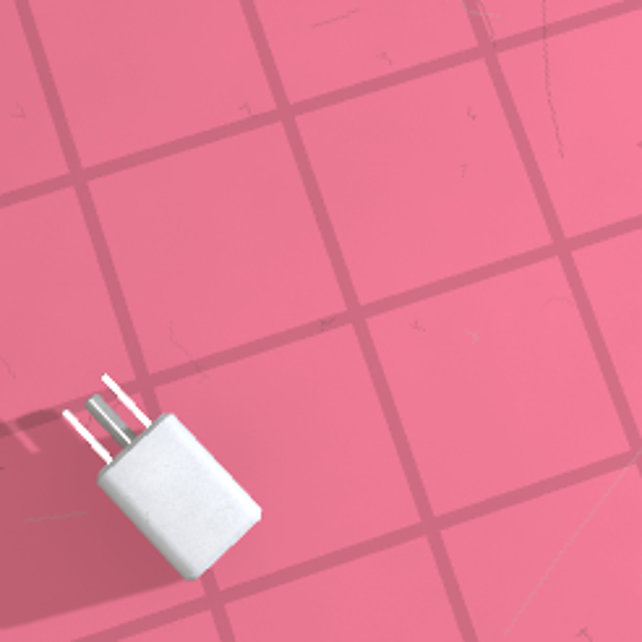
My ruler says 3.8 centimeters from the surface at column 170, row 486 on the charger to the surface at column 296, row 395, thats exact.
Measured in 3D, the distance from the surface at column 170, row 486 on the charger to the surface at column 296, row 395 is 3.8 centimeters.
